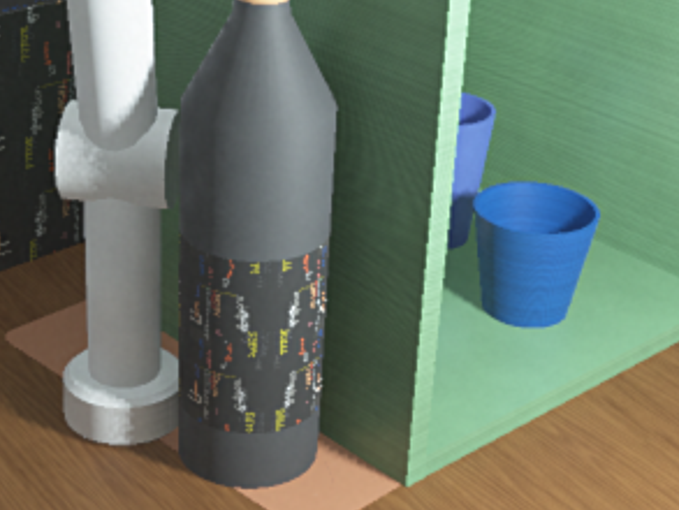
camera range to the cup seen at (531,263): 1062mm
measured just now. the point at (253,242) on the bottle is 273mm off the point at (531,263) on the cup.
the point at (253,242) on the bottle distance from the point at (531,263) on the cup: 273mm
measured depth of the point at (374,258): 905mm
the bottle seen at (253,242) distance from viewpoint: 857mm
